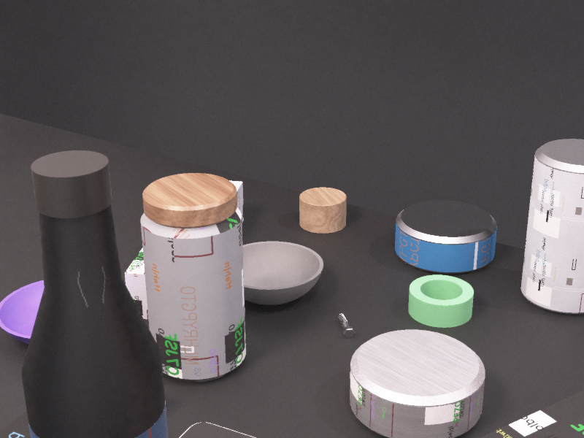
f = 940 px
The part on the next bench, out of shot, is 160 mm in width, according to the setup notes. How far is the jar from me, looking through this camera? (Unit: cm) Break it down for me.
Real size ≈ 6.4 cm
Opposite edges: (145, 280), (243, 274)
Size in pixels = √((243 - 145)² + (280 - 274)²) = 98 px
Distance = focal length · real size / size in pixels = 940 · 6.4 / 98 = 61.4 cm
